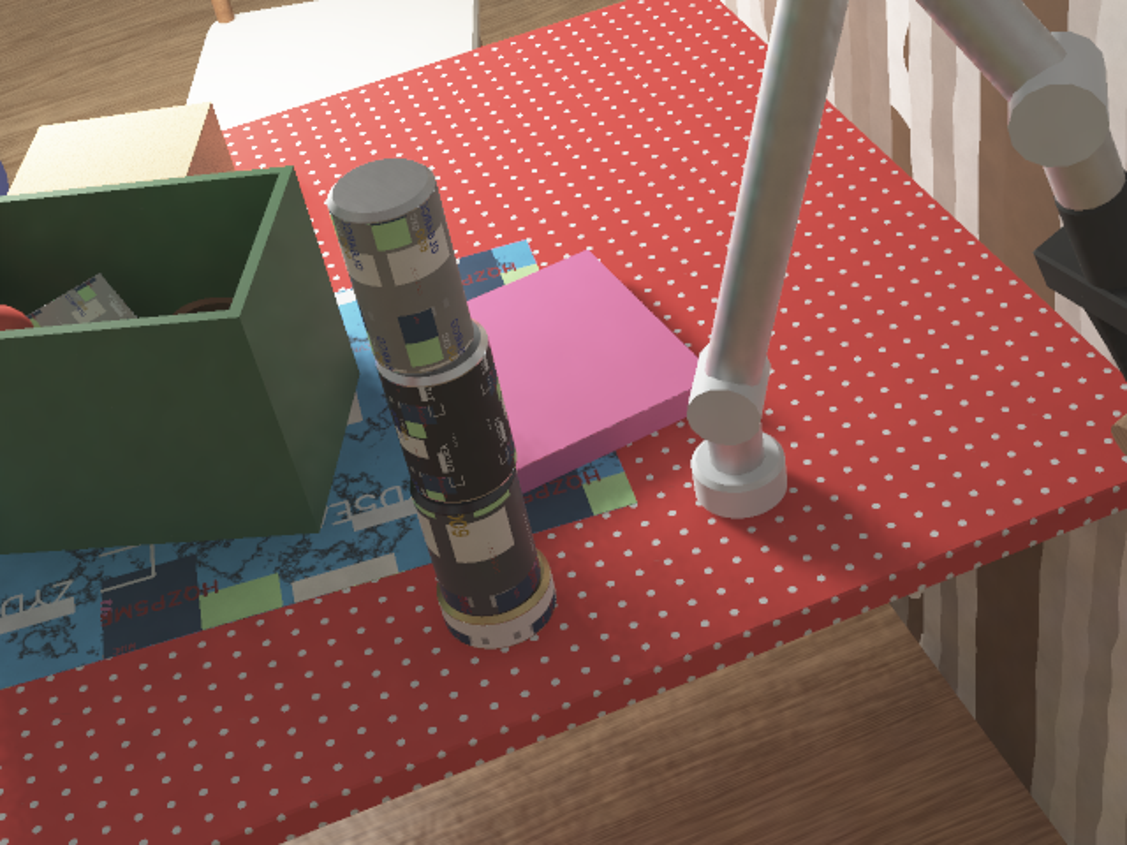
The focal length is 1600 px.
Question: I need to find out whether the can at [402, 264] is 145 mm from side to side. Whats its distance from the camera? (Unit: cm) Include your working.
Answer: True span: about 6.3 cm
Endpoints: (351, 279), (454, 253)
Span in pixels = sqrt((454 - 351)^2 + (279 - 253)^2) = 106 px
Depth = focal length * true span / span in pixels = 1600 * 6.3 / 106 = 95.1 cm
